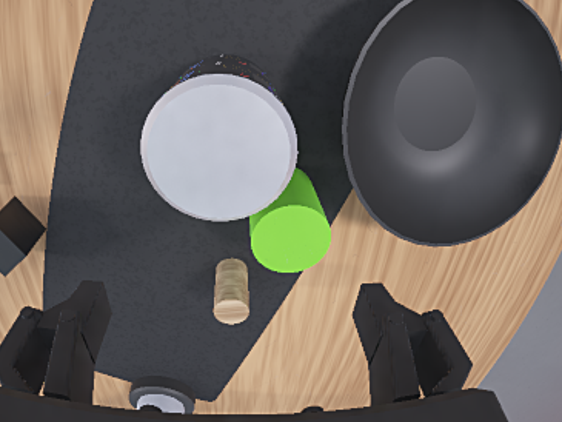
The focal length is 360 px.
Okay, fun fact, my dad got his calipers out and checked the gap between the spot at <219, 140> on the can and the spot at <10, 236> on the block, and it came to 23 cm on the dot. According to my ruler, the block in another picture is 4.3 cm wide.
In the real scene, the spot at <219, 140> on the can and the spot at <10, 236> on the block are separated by 23 cm, point to point.
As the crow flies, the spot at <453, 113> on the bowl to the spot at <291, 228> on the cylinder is 17.7 cm.
